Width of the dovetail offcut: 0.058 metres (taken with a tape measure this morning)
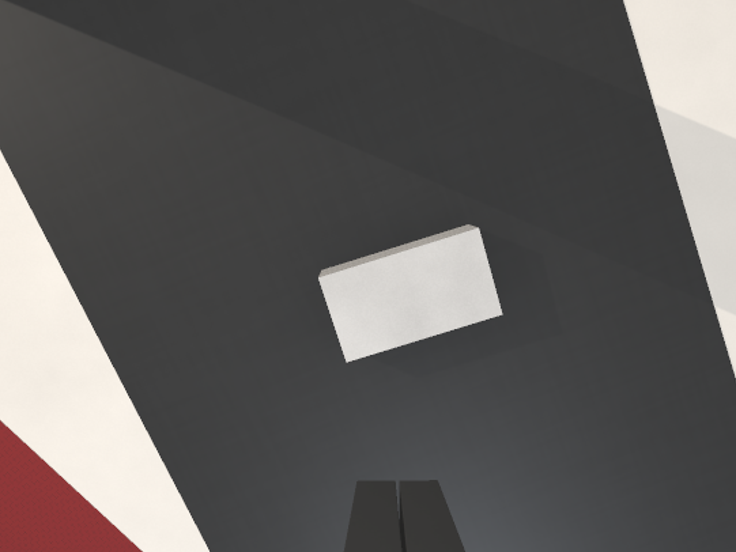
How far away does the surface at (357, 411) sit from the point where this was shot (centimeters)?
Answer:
Roughly 25.2 cm
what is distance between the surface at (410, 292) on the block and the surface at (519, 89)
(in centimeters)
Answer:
Roughly 9.8 cm
